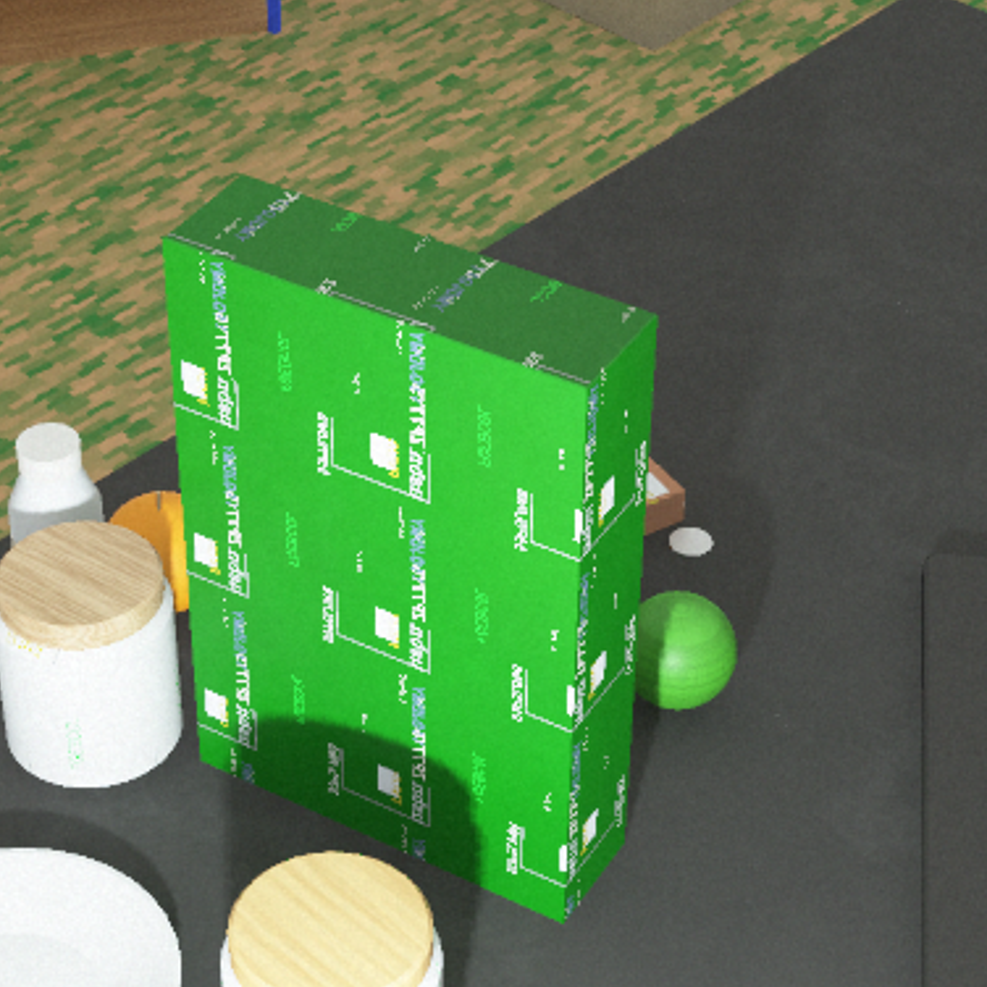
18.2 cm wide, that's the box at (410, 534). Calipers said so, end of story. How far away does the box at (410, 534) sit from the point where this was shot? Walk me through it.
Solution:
Physical span ≈ 18.2 cm (your figure)
Edges: (184, 534), (640, 563)
Span in the image = √((640 − 184)² + (563 − 534)²) = 457 px
Focal length ≈ 2720 px
Distance = focal length × physical span ÷ span in the image = 2720 × 18.2 ÷ 457 = 108.3 cm
